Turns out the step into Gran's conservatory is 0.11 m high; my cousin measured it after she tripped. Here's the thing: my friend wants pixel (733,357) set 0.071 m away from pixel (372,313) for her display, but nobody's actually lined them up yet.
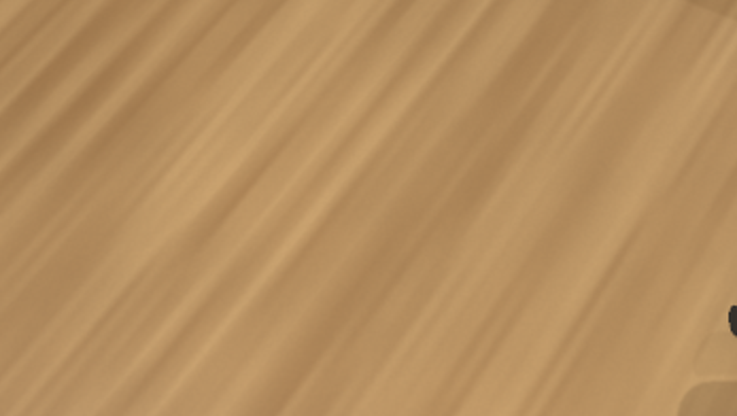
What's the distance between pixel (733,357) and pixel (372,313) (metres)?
0.069 m.
